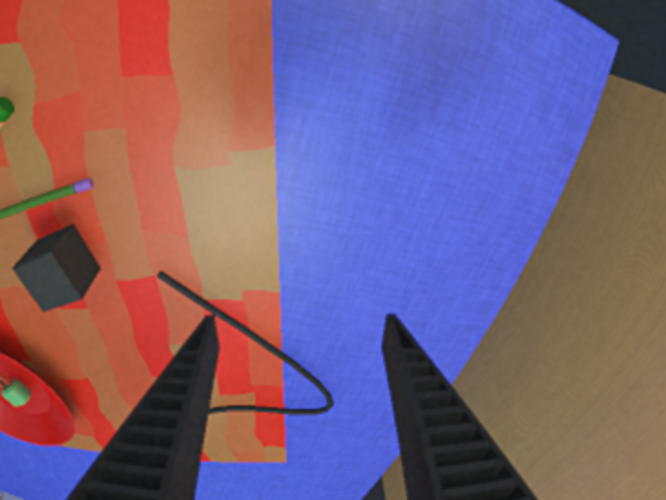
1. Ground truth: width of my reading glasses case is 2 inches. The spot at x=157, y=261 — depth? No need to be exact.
10 inches.
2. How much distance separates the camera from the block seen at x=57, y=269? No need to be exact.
8 inches.
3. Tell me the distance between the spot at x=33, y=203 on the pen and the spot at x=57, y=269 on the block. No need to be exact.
2 inches.
